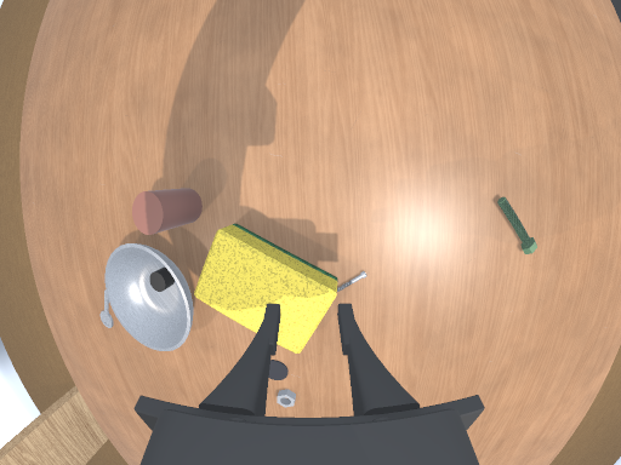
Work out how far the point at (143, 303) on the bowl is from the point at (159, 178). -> 119 millimeters
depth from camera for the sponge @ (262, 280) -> 168 millimeters
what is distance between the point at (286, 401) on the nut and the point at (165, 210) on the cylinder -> 198 millimeters
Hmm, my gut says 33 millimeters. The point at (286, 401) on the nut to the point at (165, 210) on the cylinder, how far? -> 198 millimeters
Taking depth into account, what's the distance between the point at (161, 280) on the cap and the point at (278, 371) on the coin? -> 126 millimeters
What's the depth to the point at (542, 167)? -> 155 millimeters
